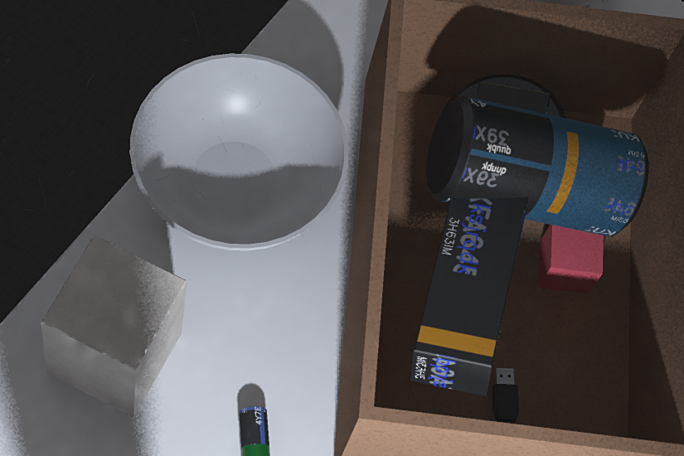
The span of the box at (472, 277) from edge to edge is 4.5 cm.
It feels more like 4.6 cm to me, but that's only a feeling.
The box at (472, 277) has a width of 4.5 cm.
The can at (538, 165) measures 6.5 cm across.
